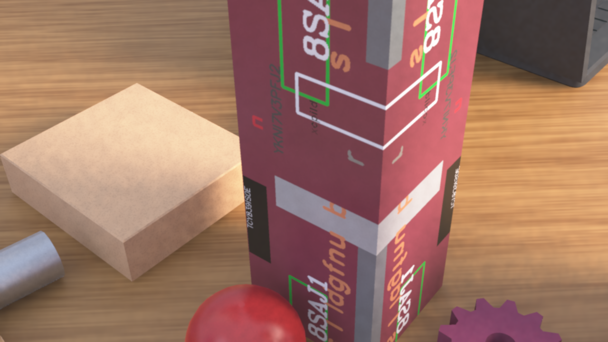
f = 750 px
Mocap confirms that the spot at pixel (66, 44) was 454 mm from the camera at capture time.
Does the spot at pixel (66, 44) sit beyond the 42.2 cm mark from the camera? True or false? True.
